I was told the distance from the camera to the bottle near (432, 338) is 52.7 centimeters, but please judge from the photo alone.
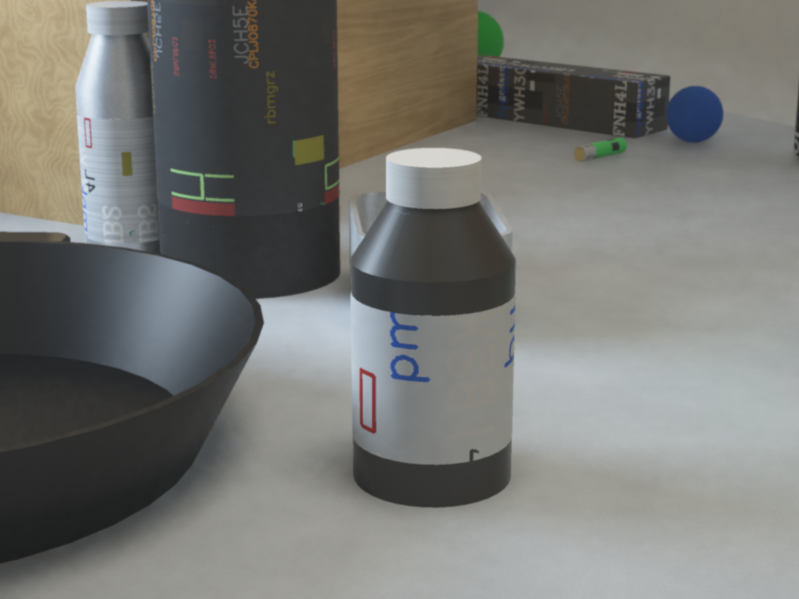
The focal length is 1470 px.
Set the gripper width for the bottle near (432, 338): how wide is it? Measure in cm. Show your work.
Depth ≈ 46.7 cm
Edges: (351, 327), (514, 327)
Apparent size = 514 − 351 = 163 px
Real size = depth × apparent size / focal length = 46.7 × 163 / 1470 = 5.2 cm
